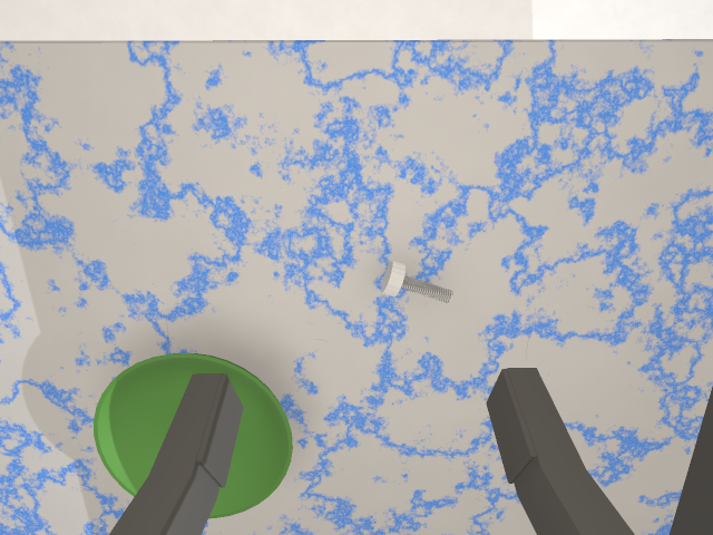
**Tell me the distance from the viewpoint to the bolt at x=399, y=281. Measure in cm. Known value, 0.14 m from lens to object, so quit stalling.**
14 cm

